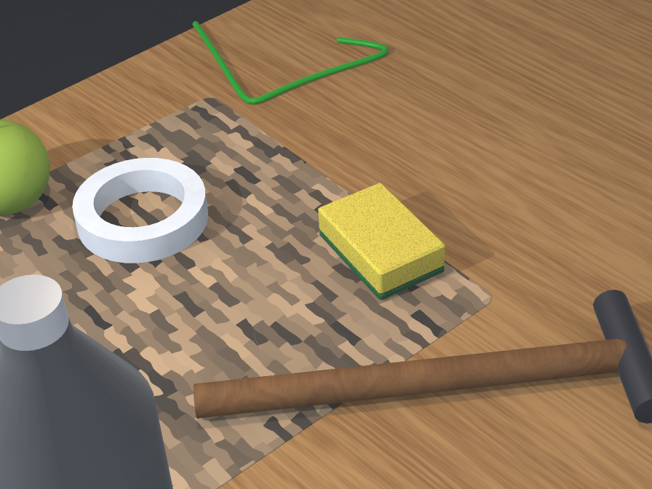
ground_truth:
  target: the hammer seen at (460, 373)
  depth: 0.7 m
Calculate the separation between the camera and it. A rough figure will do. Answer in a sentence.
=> It's 0.7 m away.
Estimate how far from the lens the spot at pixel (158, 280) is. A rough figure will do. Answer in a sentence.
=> That's 0.8 m.
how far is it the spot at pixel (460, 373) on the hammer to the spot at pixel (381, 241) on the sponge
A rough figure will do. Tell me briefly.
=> 0.12 m
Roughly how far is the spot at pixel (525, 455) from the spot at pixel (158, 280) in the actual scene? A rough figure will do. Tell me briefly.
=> Straight line: 0.27 m.
